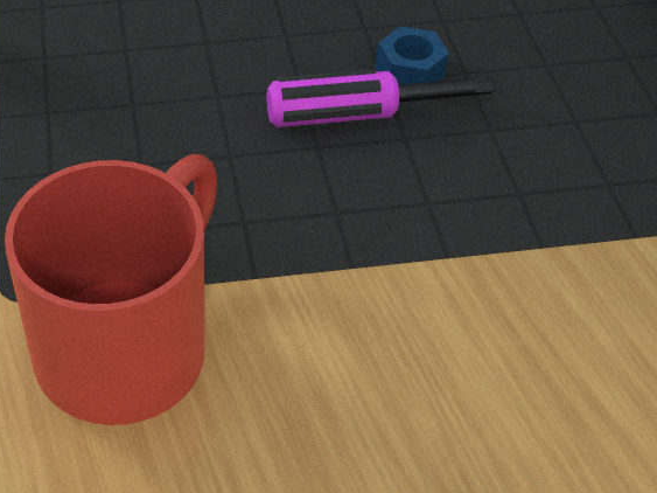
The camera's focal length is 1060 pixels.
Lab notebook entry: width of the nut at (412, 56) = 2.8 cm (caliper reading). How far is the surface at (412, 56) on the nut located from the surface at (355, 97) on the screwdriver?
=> 5.2 cm
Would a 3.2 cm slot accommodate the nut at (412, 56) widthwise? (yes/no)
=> yes
